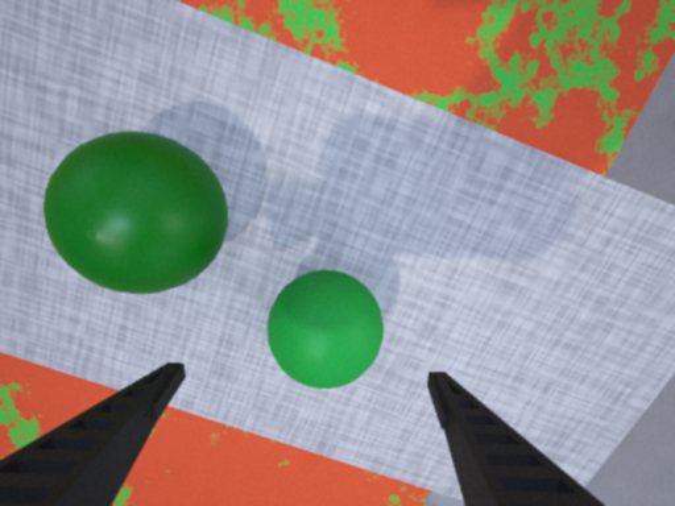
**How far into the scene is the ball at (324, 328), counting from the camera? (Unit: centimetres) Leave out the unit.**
14.5

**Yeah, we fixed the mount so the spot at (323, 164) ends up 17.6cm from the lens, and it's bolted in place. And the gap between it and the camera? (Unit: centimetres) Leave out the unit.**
17.6

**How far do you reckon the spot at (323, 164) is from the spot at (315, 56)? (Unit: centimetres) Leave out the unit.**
4.7

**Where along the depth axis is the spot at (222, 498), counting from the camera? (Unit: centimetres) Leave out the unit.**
24.5

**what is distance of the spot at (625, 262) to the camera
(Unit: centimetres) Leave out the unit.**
18.6

